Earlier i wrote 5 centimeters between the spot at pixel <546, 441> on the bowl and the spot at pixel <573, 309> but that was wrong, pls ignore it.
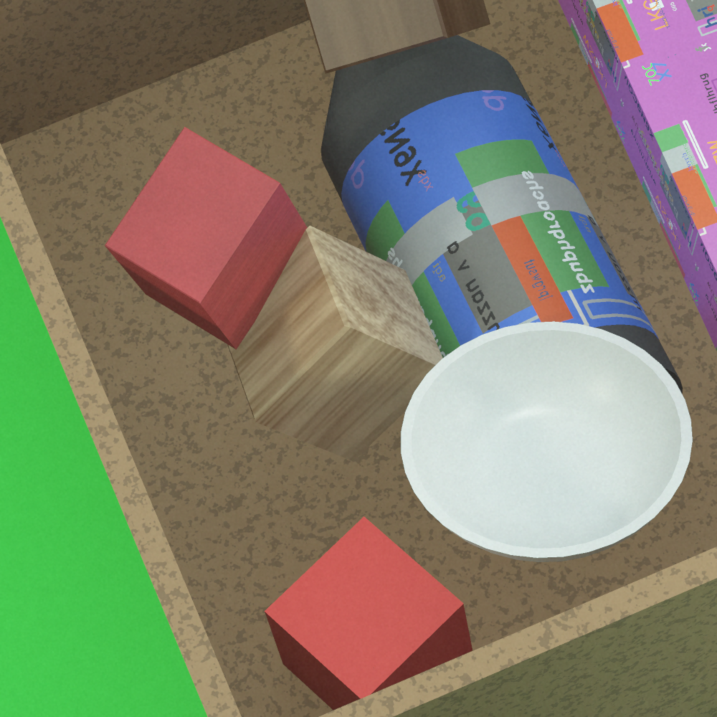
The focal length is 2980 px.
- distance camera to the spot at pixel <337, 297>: 86 centimeters
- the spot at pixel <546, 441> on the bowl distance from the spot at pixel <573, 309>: 4 centimeters
